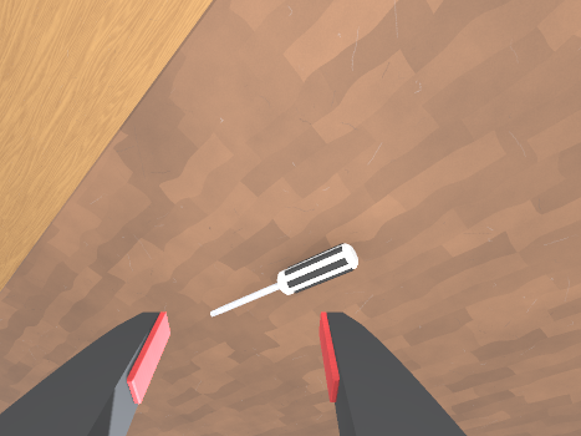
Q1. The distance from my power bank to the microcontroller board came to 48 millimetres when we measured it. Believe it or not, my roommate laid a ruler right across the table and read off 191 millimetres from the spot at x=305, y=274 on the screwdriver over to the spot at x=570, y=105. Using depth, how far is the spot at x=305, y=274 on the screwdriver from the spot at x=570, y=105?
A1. The Euclidean distance from the spot at x=305, y=274 on the screwdriver to the spot at x=570, y=105 measures 191 millimetres.

